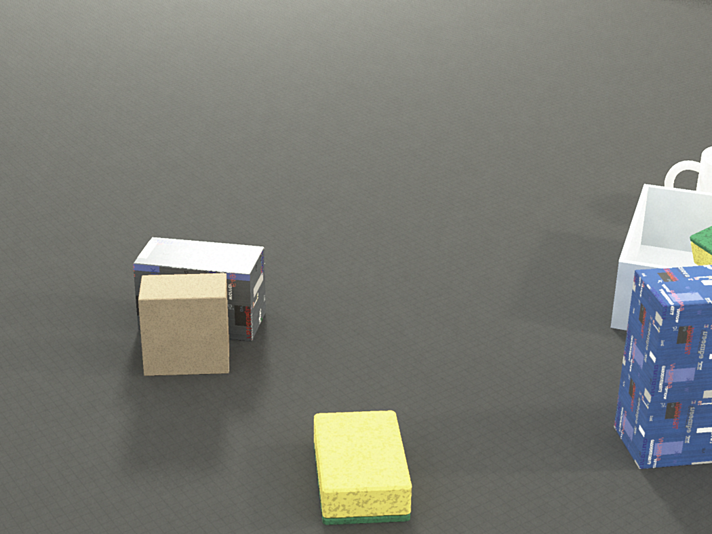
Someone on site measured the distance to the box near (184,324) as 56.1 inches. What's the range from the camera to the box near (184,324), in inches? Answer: The camera is 56.1 inches from the box near (184,324).
